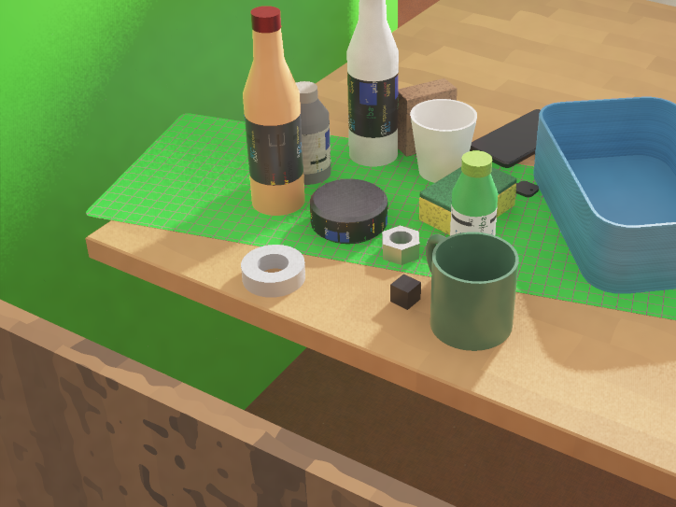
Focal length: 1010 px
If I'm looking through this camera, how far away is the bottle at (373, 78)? around 45.8 in
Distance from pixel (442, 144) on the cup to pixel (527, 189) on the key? around 4.6 in
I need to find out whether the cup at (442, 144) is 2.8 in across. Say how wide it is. around 2.7 in
